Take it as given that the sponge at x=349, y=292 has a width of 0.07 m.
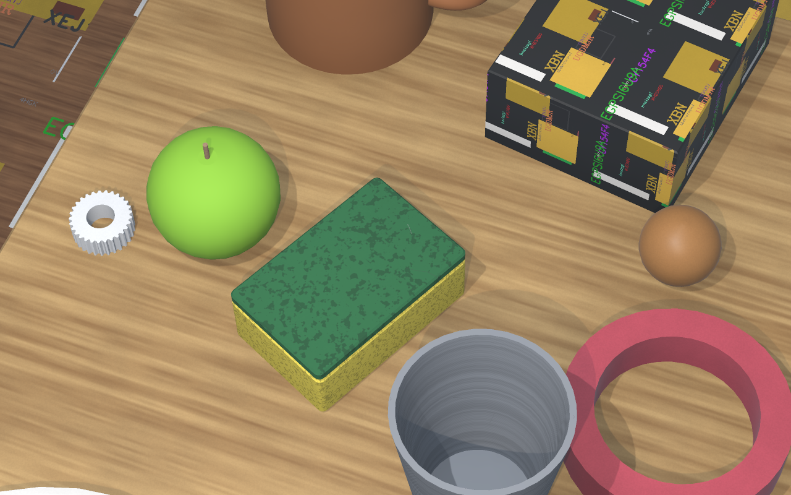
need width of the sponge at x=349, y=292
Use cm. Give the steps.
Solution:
True span = 7.0 cm (from the question)
Answer: 7.0 cm
